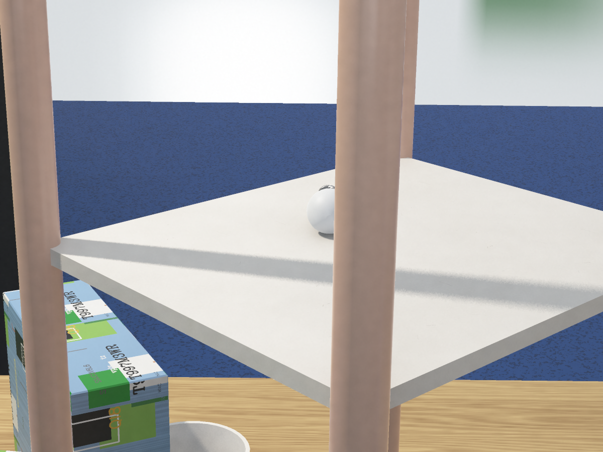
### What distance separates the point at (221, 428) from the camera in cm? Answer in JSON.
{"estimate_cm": 83.8}

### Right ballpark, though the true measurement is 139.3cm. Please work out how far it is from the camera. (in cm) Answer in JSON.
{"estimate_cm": 139.3}

